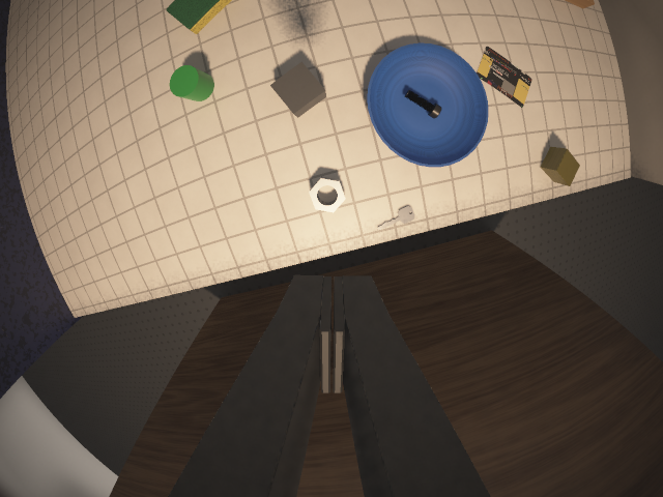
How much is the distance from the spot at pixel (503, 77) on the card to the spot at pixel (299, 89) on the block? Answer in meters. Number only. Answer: 0.278
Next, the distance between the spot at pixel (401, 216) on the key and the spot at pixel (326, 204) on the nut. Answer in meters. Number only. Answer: 0.099
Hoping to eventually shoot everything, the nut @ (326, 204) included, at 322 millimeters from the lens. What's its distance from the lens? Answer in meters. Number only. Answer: 0.343
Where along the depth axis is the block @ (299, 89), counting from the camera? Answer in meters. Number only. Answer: 0.268
